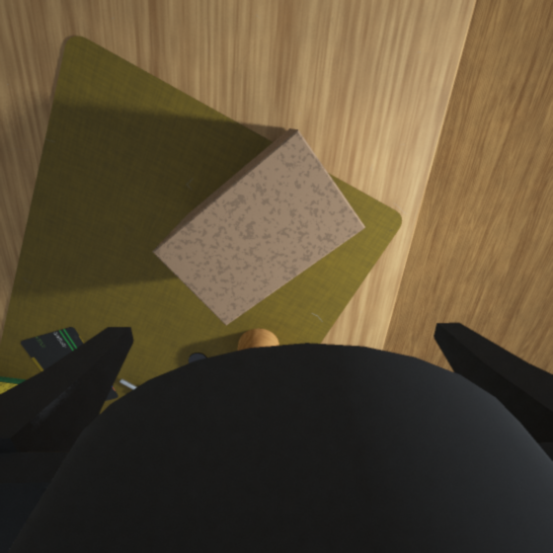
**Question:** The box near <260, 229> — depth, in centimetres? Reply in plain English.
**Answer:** Measured from the camera, the box near <260, 229> is 17.2cm away.

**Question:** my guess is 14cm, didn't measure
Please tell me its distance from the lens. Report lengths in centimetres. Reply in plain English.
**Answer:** The camera depth at the box near <260, 229> is 17.2cm.

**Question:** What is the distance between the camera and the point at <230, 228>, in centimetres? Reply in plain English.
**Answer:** The point at <230, 228> sits 17.2cm from the camera.

